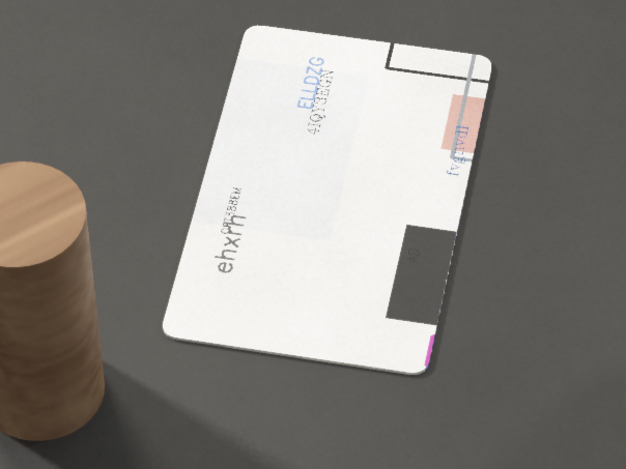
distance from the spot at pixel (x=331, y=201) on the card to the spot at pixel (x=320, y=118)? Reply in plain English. From the spot at pixel (x=331, y=201) on the card to the spot at pixel (x=320, y=118) it is 2.3 cm.
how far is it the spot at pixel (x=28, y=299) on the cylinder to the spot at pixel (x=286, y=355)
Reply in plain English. The distance from the spot at pixel (x=28, y=299) on the cylinder to the spot at pixel (x=286, y=355) is 6.8 cm.
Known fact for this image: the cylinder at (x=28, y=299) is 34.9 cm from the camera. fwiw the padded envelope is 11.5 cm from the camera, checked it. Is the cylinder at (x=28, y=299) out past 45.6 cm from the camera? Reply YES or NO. NO
